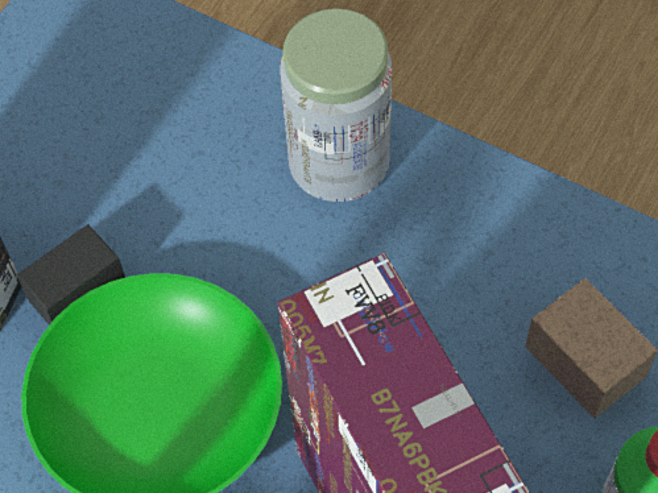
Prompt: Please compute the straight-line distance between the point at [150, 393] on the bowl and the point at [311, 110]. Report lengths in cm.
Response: 21 cm

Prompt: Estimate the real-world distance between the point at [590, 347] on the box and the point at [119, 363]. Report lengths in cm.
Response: 30.5 cm

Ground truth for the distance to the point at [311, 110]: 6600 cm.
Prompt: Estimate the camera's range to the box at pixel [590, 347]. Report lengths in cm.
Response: 87.3 cm

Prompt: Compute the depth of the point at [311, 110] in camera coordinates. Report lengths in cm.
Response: 6600 cm can't be right. It looks like about 88.2 cm.

